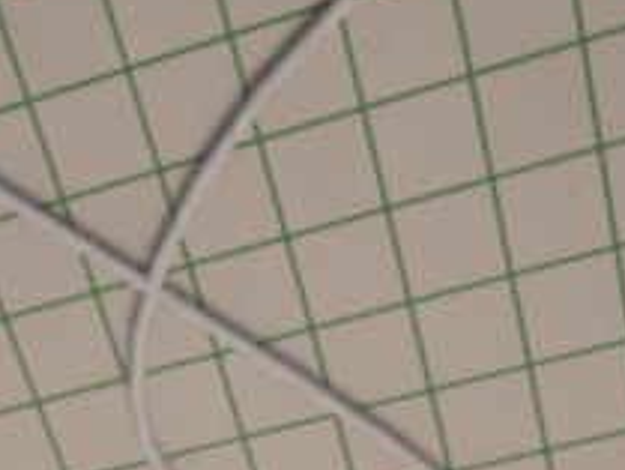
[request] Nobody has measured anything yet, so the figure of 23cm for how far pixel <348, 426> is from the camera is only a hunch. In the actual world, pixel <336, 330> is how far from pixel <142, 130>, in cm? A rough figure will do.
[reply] 7cm.
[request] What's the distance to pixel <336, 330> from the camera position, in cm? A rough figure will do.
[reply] 26cm.
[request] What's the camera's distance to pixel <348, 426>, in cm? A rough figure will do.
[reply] 27cm.
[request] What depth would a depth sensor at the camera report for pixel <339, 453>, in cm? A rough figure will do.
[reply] 27cm.
